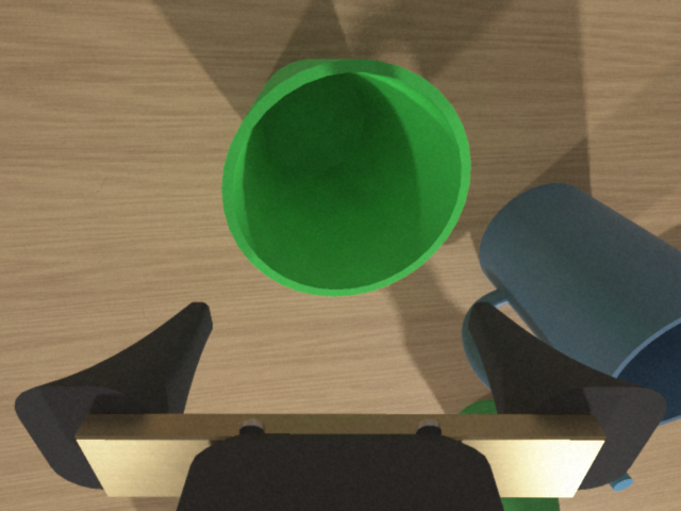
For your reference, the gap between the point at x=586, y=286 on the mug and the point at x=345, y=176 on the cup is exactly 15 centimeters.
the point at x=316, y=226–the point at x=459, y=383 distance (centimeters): 28
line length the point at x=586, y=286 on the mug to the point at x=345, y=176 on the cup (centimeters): 15
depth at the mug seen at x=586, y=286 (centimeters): 23
